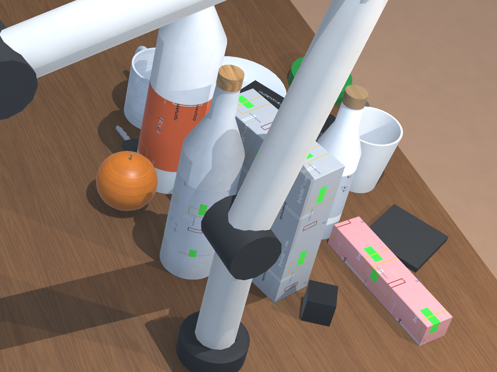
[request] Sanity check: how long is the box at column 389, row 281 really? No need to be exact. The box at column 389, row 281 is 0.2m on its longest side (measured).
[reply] 0.2m
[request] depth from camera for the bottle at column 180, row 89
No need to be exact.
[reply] about 1.5m
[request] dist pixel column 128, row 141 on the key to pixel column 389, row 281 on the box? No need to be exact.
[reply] about 0.4m
